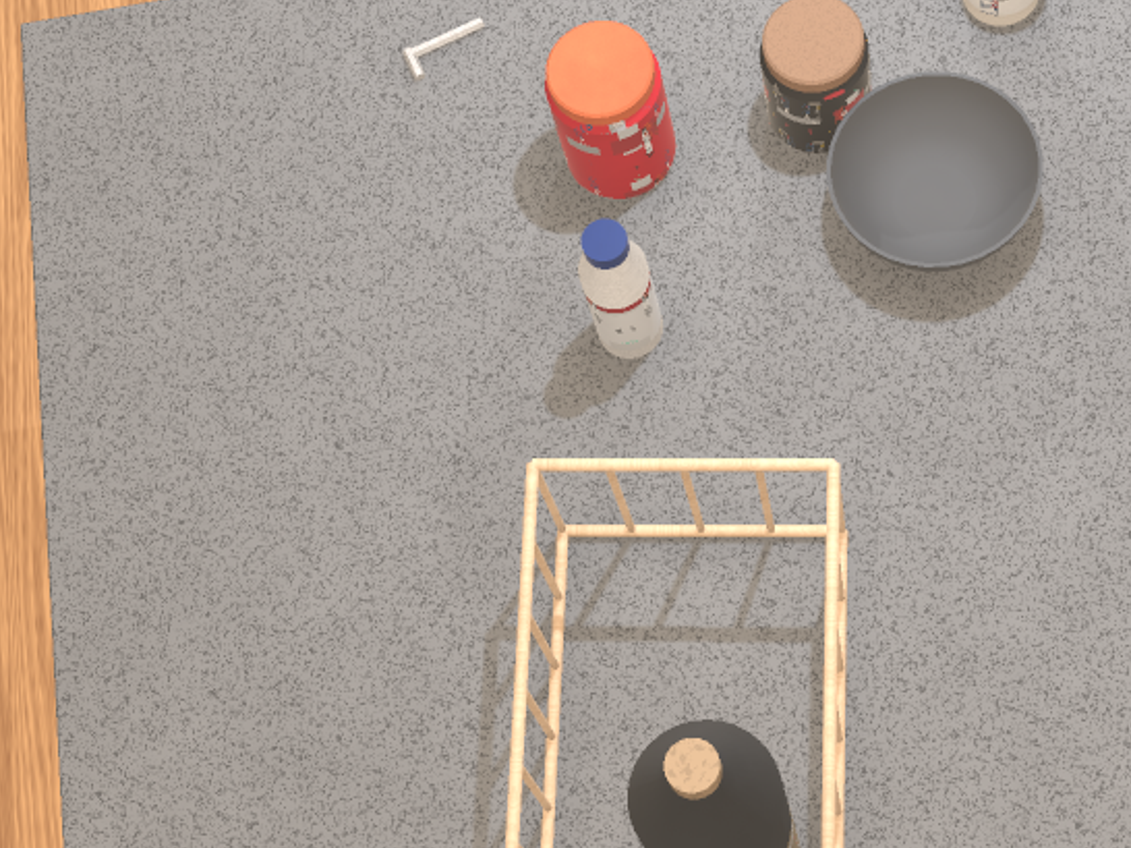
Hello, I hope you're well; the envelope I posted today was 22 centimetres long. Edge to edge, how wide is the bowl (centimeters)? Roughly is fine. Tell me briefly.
15 centimetres
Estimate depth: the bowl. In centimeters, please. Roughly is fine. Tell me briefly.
It's 178 centimetres away.
